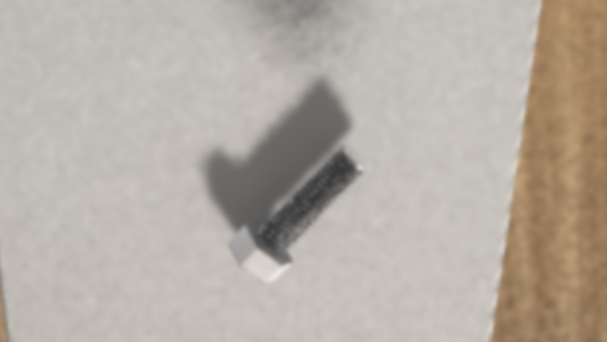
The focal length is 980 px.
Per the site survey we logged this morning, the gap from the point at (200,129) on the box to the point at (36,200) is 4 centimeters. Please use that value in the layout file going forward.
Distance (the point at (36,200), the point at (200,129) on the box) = 4 centimeters
